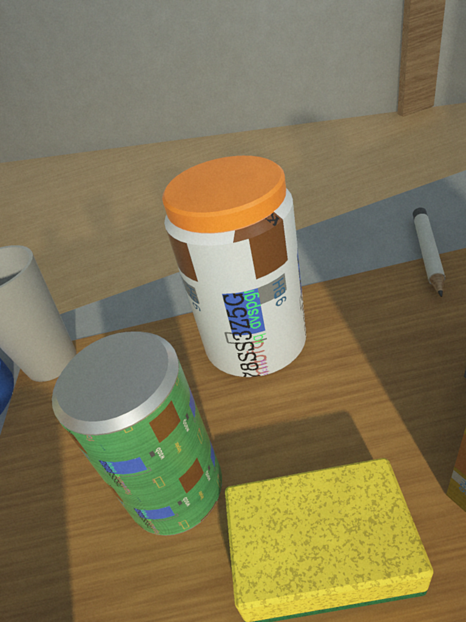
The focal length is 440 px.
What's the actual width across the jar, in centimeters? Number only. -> 8.4
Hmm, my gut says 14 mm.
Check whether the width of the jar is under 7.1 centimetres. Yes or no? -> no
